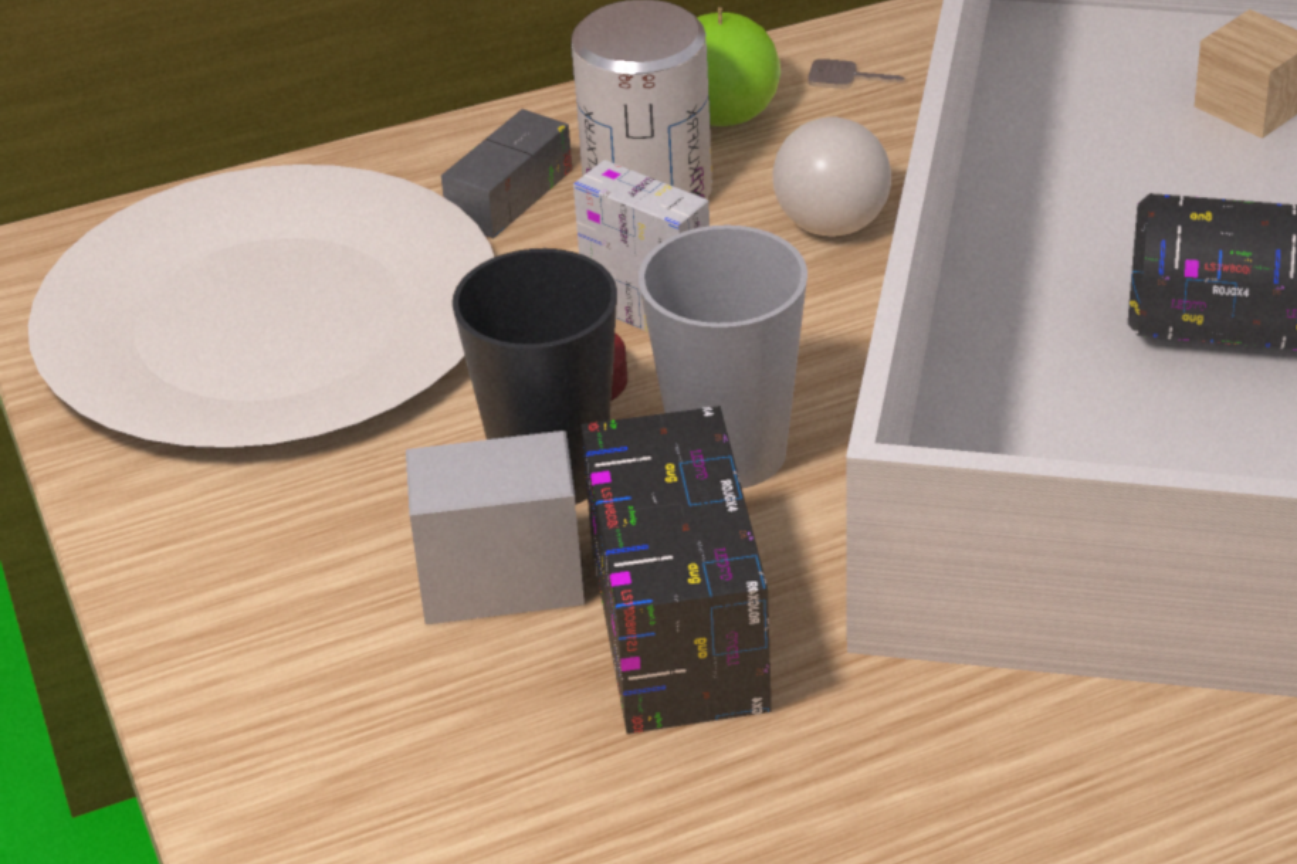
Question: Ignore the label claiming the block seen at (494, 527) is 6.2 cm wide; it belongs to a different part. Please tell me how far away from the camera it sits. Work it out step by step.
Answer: Real span: about 7.4 cm
Edges: (413, 537), (575, 518)
Span in pixels = sqrt((575 - 413)^2 + (537 - 518)^2) = 163 px
Focal length: about 2570 px
Distance = focal length * real span / span in pixels = 2570 * 7.4 / 163 = 116.7 cm
